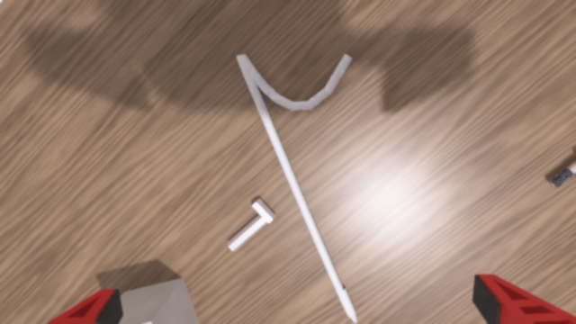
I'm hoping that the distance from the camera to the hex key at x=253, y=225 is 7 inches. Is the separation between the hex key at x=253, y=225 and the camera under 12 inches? Yes
